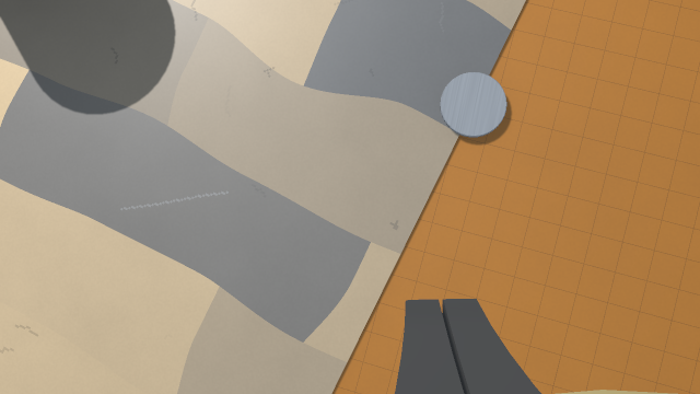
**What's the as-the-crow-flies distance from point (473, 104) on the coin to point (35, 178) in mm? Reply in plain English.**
That's roughly 140mm.

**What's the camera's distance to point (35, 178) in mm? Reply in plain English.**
I'd say 189mm.

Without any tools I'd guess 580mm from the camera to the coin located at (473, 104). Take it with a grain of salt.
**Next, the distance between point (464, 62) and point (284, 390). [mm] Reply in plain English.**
Estimated: 113mm.

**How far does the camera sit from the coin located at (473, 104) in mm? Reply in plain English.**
177mm, roughly.

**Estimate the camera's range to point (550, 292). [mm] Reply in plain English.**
About 173mm from the camera.

